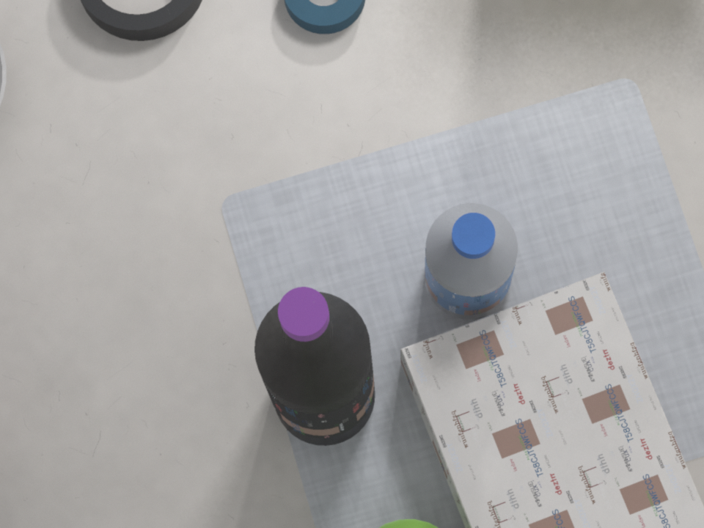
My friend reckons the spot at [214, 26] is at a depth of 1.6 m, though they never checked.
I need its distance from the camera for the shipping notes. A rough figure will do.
About 1.5 m
